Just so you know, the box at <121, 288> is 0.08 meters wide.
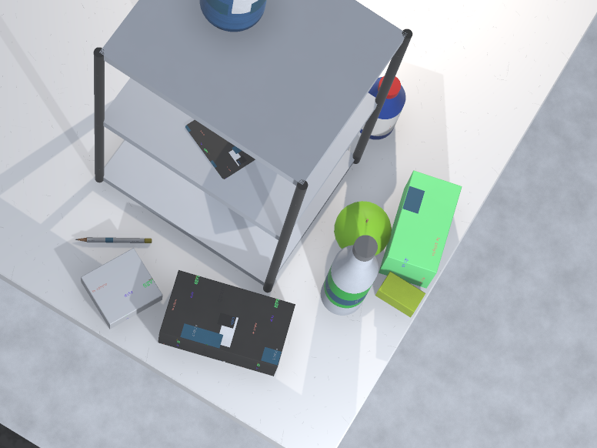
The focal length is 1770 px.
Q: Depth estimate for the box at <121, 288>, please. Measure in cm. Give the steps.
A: Actual size = 8.0 cm (given)
Opposite edges: (94, 303), (149, 272)
Apparent size = √((149 − 94)² + (303 − 272)²) = 63 px
Depth = focal length × actual size ÷ apparent size = 1770 × 8.0 ÷ 63 = 224.8 cm
